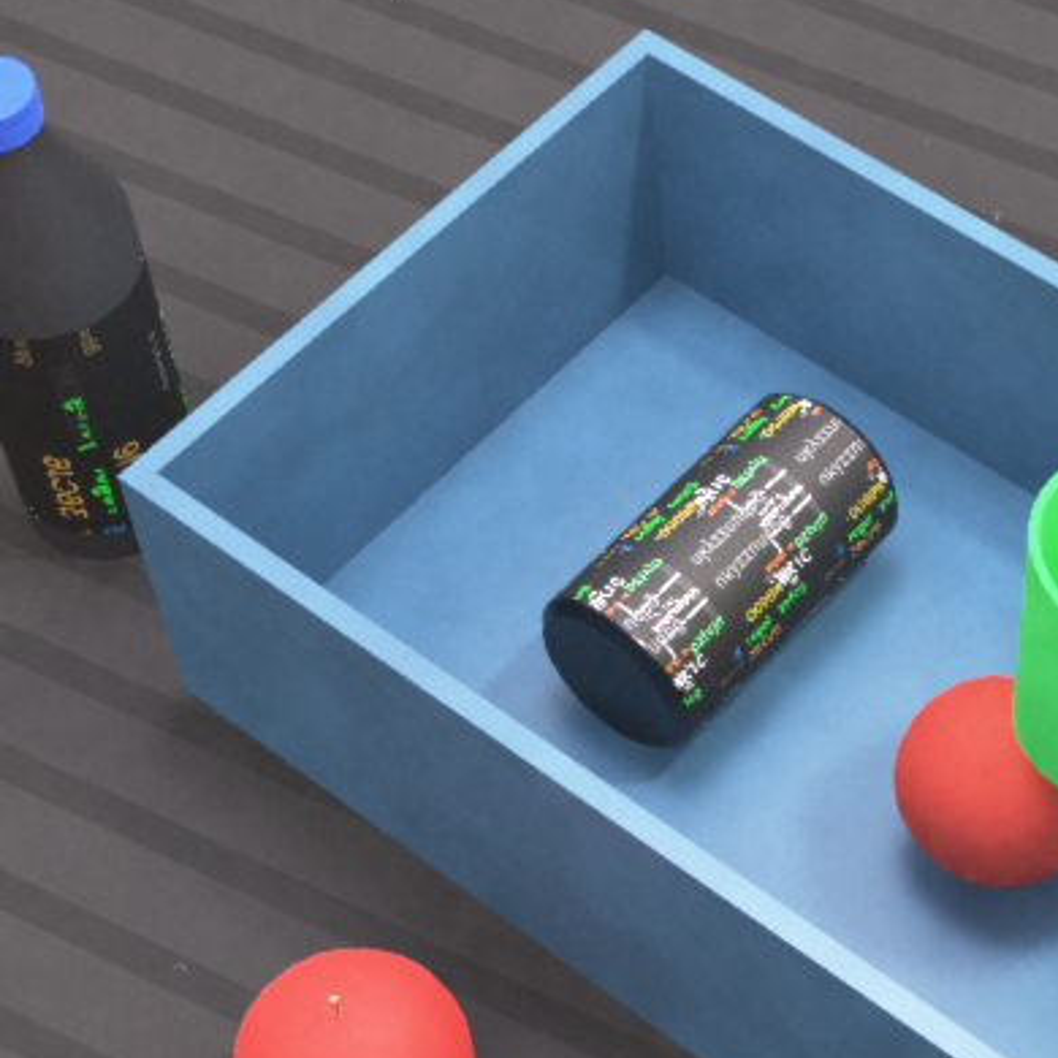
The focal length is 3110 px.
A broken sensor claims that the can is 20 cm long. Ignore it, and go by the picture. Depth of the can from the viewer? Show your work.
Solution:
Real size ≈ 13.4 cm
Endpoints: (585, 704), (859, 430)
Apparent size = √((859 − 585)² + (704 − 430)²) = 387 px
Distance = focal length × real size / apparent size = 3110 × 13.4 / 387 = 107.7 cm
